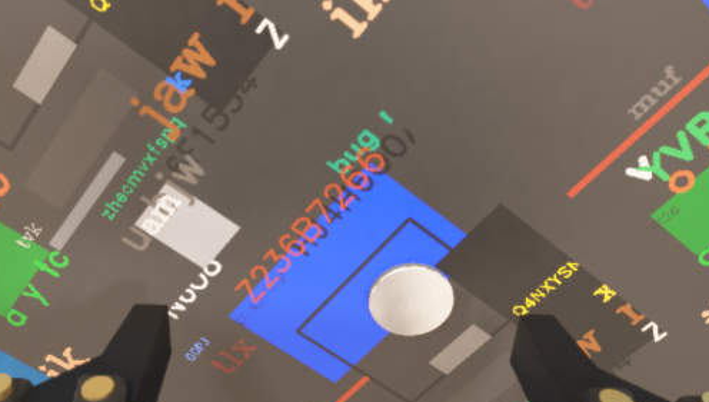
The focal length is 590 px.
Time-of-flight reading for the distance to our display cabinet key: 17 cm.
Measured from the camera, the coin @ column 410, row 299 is 13 cm away.
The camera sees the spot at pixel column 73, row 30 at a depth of 10 cm.
